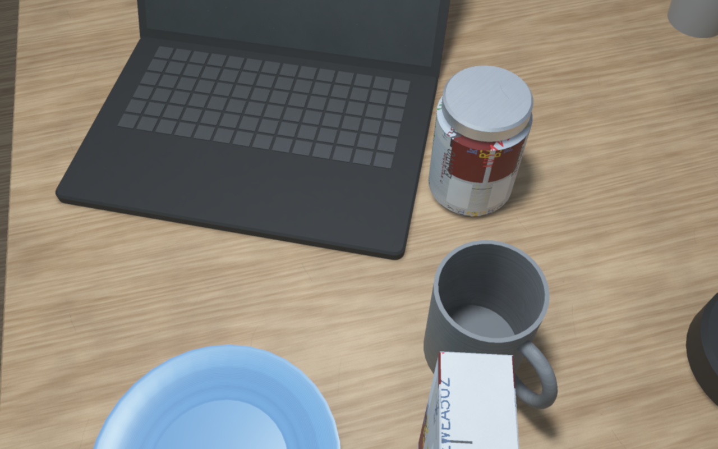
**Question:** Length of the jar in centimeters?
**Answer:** 12.7

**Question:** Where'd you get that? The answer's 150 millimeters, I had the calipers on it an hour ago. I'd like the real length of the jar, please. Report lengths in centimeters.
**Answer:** 15

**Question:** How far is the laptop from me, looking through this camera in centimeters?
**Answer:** 75.3

